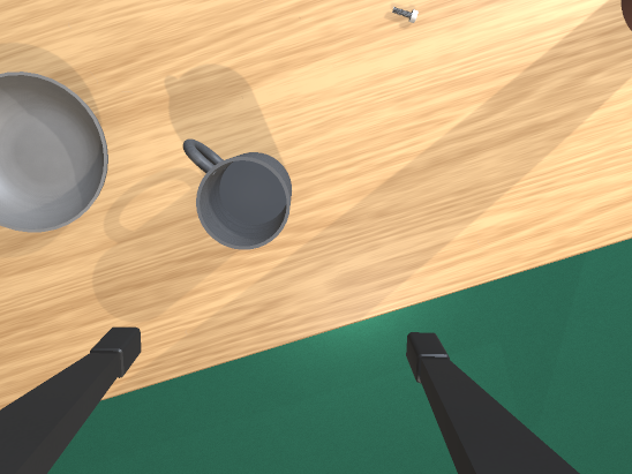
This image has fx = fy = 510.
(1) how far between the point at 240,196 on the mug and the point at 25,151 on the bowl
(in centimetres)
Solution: Around 21.8 cm
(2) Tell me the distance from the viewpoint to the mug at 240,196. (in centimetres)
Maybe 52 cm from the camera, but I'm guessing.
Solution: Around 52.3 cm
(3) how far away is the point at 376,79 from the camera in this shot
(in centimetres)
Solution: Around 50.9 cm
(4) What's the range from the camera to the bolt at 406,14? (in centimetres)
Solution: Around 49 cm
